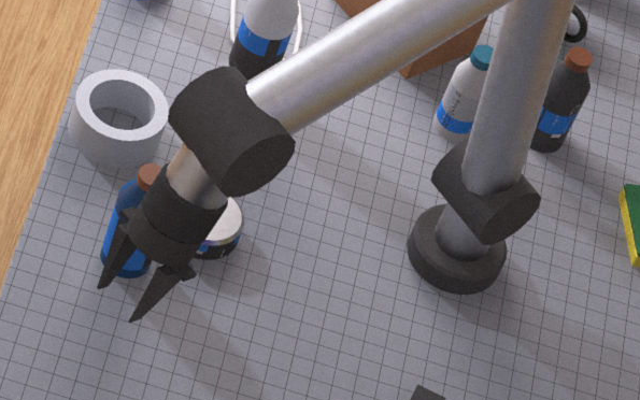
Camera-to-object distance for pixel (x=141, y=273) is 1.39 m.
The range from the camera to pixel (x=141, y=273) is 1.39 m.
